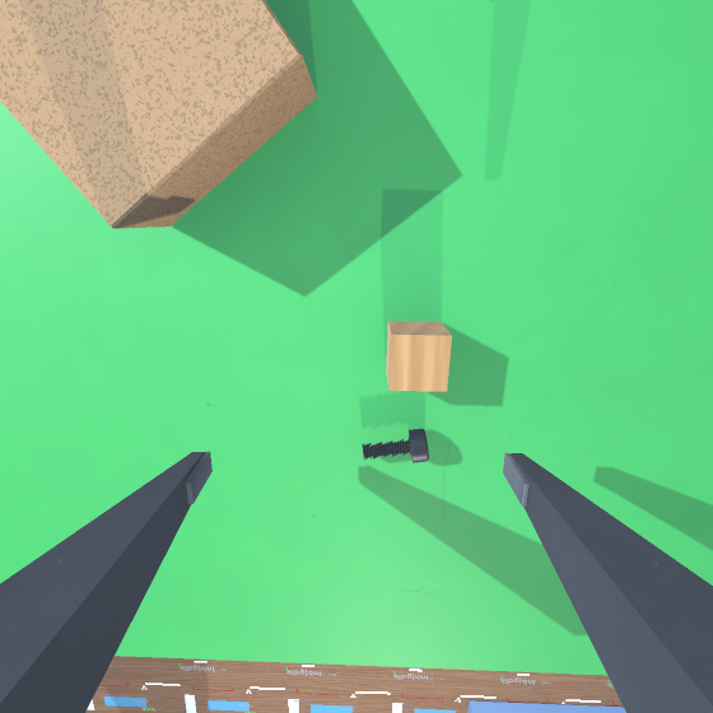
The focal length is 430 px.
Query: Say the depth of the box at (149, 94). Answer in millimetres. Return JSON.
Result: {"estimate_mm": 125}
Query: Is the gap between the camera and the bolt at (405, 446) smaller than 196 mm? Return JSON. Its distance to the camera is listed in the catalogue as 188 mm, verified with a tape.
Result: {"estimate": true}
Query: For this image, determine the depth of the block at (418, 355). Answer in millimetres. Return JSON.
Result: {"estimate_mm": 161}
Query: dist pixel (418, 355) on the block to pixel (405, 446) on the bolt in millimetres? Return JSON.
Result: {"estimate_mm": 48}
